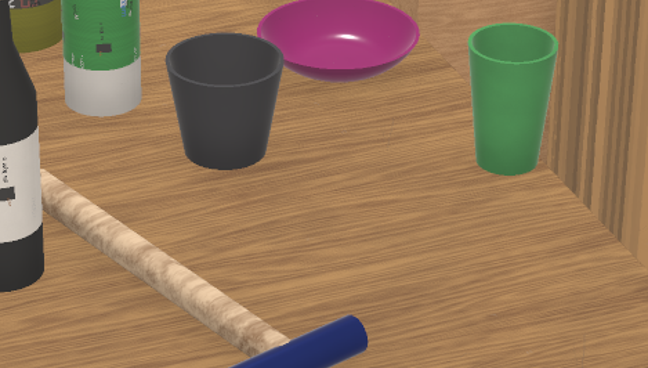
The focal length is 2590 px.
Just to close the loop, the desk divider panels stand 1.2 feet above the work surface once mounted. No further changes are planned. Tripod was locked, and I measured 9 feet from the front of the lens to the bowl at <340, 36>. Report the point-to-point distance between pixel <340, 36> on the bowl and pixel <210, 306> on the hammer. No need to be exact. about 2 feet
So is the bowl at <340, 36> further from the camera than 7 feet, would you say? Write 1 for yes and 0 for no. 1
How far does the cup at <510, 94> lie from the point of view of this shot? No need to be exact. about 8 feet
